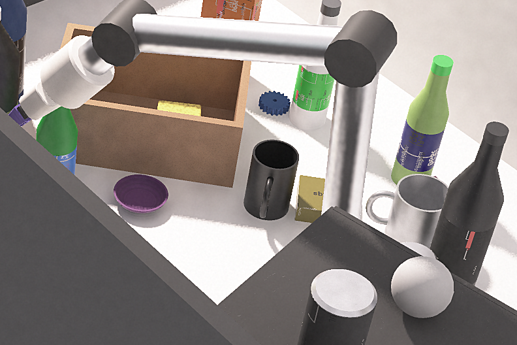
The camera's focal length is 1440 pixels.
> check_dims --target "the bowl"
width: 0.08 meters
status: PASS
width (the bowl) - 0.08 meters
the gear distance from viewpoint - 2.31 meters
